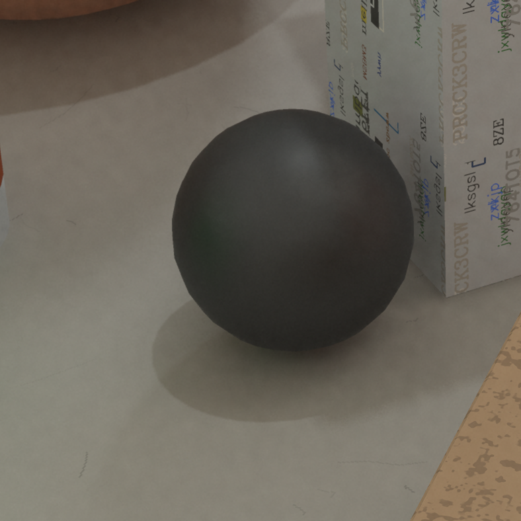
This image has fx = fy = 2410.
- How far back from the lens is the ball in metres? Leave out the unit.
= 0.537
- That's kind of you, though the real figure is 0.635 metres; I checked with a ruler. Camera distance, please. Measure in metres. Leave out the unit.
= 0.635
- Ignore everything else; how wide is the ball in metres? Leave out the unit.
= 0.066
